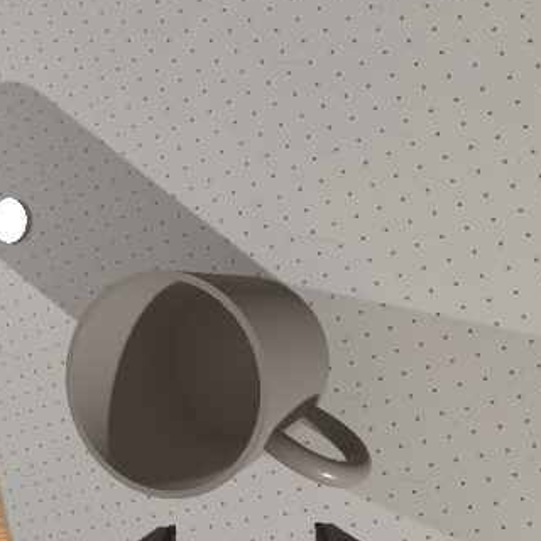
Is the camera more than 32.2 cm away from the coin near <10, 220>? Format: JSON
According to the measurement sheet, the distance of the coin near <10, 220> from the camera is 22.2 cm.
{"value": false}

